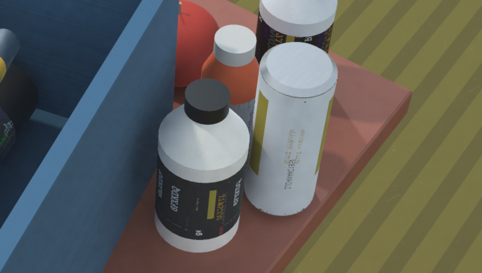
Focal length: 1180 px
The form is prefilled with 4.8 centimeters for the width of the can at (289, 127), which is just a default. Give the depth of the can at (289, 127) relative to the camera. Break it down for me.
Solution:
Physical size ≈ 5.2 cm
Edges: (251, 124), (325, 134)
Apparent size = √((325 - 251)² + (134 - 124)²) = 75 px
Depth = focal length · physical size / apparent size = 1180 · 5.2 / 75 = 81.8 cm
